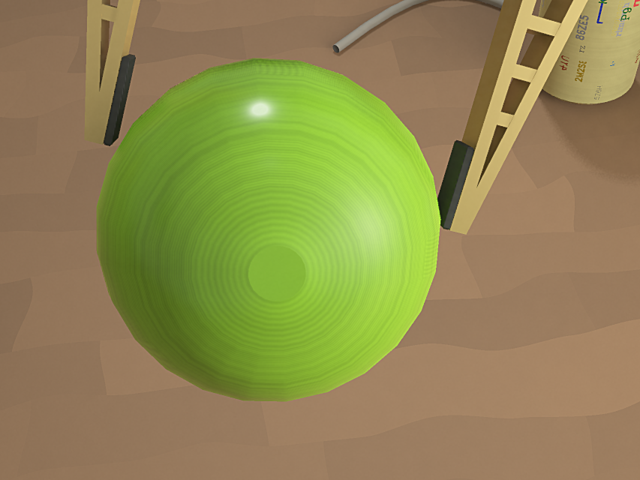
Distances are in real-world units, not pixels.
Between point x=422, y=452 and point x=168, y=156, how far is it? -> approximately 27.9cm
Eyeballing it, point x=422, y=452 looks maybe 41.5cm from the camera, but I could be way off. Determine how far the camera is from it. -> approximately 42.1cm
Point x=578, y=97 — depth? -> approximately 56.8cm
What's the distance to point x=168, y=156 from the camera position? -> approximately 18.2cm
